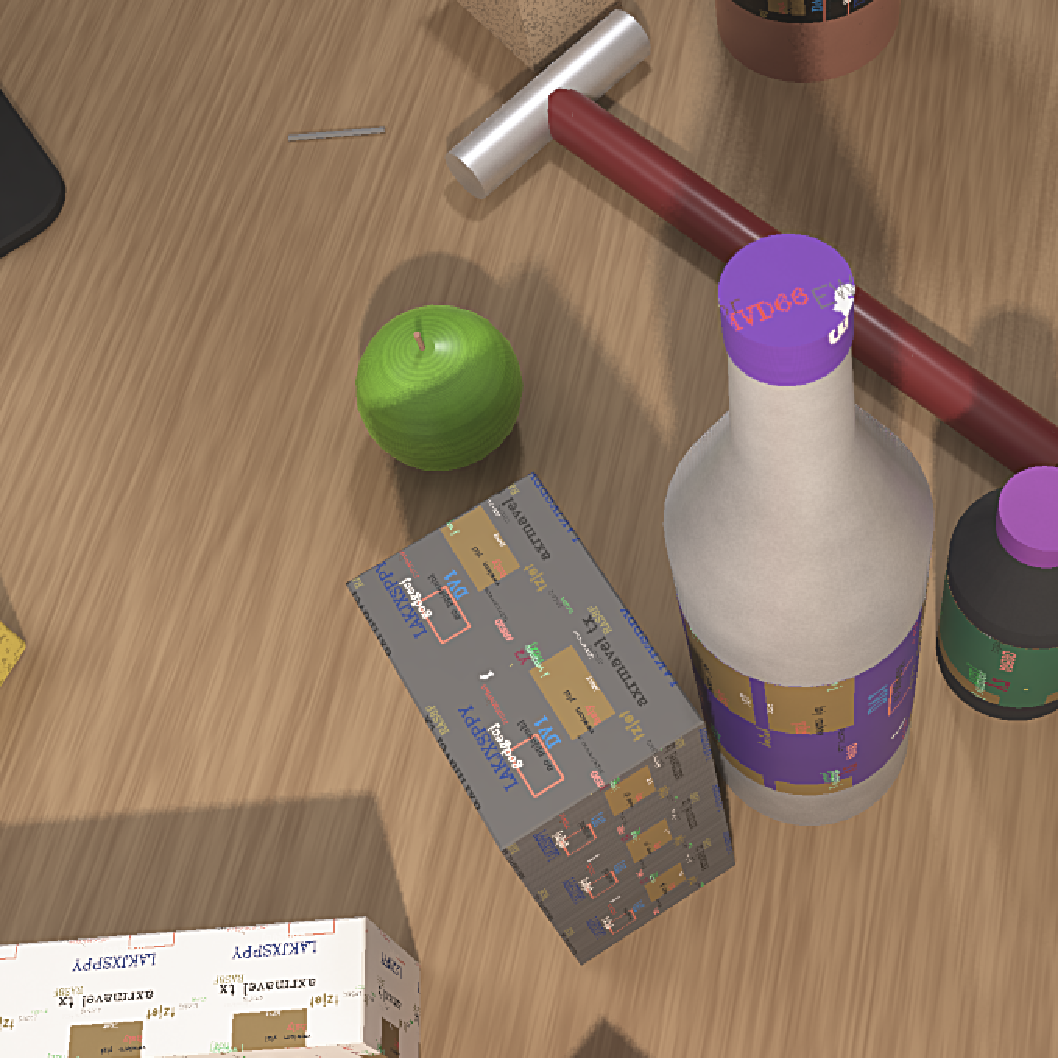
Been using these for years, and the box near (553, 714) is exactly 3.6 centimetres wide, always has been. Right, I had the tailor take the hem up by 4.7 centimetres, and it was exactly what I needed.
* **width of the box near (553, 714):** 3.6 centimetres
